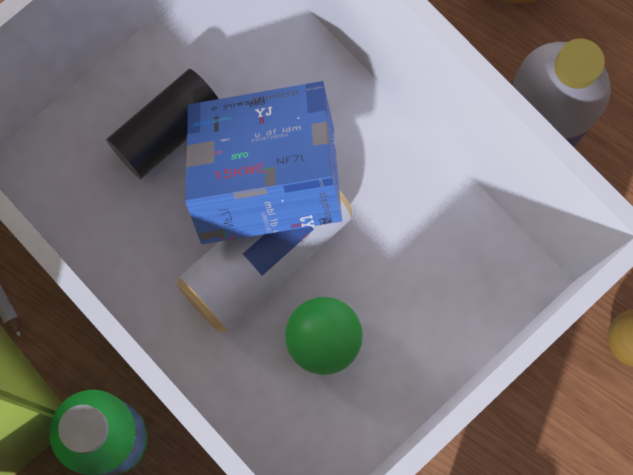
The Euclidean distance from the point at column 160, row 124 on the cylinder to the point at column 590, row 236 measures 32.3 centimetres.
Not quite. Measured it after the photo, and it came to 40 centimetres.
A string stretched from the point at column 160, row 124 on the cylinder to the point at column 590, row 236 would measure 40 centimetres.
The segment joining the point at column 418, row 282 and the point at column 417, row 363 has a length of 7.7 centimetres.
